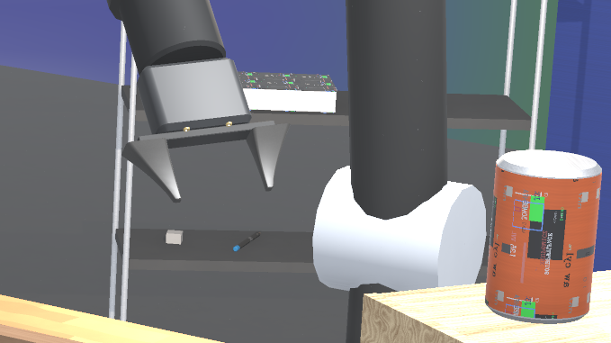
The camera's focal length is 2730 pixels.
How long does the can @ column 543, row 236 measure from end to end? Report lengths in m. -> 0.12 metres
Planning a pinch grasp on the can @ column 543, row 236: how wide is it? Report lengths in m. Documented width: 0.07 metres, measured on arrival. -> 0.07 metres
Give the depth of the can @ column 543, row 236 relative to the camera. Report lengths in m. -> 1.82 metres
